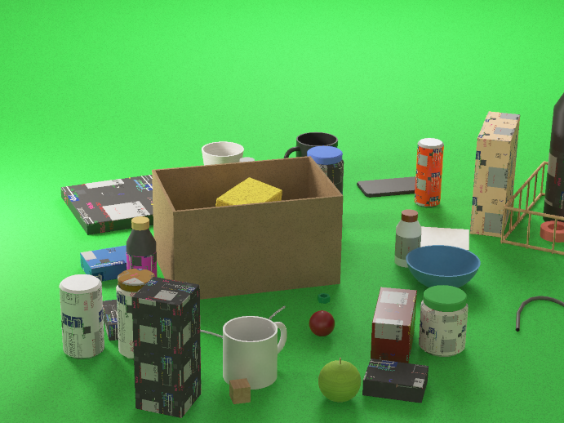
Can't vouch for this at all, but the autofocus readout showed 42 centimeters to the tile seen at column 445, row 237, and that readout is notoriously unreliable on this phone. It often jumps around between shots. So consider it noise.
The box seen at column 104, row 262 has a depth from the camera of 237 centimeters.
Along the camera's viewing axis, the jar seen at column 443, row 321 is 210 centimeters out.
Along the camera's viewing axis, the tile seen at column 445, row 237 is 255 centimeters out.
